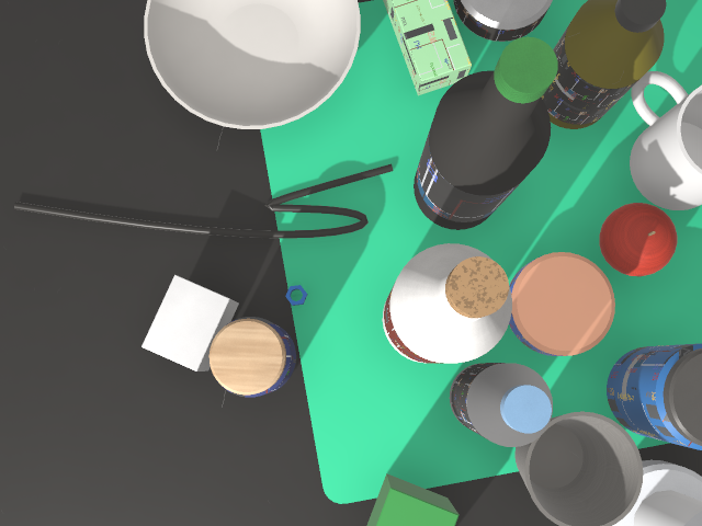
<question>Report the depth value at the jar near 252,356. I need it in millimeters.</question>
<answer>Maybe 621 mm.</answer>
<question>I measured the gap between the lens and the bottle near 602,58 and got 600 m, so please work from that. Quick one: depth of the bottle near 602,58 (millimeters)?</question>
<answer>I think there's been a mix-up: it looks like 600 mm, not 600 m.</answer>
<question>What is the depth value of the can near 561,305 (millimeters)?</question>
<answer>That's 684 mm.</answer>
